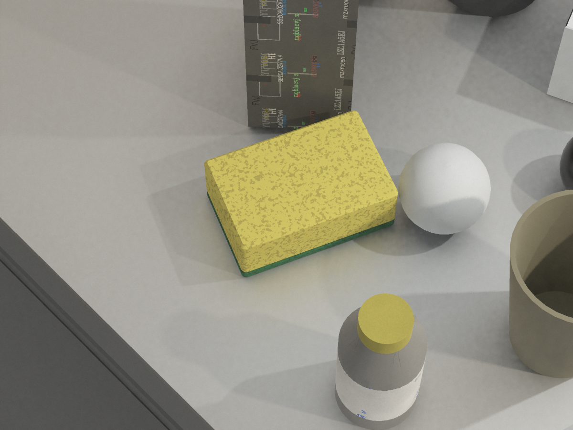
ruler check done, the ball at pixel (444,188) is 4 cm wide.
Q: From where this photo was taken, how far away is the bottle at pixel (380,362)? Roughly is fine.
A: about 59 cm
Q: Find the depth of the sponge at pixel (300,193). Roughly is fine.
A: about 67 cm
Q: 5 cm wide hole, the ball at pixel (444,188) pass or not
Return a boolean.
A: true
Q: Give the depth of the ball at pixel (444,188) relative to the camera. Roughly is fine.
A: about 66 cm
